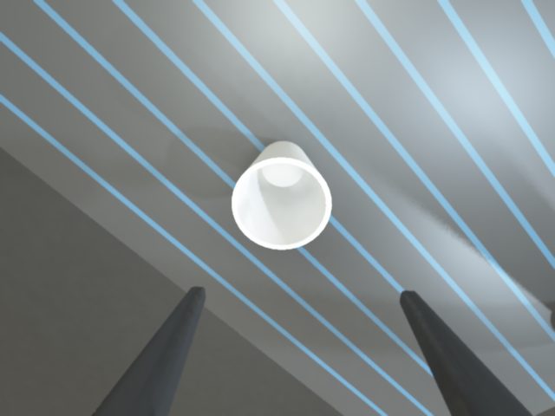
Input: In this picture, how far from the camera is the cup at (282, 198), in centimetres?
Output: 30.3
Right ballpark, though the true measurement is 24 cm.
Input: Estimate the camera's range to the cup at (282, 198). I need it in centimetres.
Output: 24
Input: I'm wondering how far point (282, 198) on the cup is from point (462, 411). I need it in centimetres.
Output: 17.7
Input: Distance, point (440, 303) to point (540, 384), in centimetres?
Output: 16.1
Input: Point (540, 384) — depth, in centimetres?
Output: 34.1
